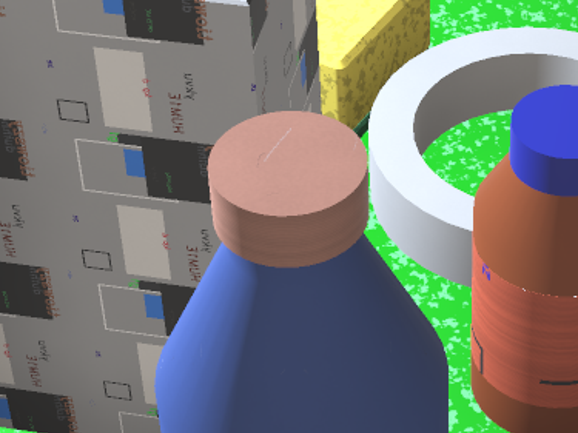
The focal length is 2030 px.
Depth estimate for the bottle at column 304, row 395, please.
The depth of the bottle at column 304, row 395 is 392 mm.

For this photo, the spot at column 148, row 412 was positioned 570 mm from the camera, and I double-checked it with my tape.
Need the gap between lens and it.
Relative to the camera, the spot at column 148, row 412 sits at a depth of 570 mm.

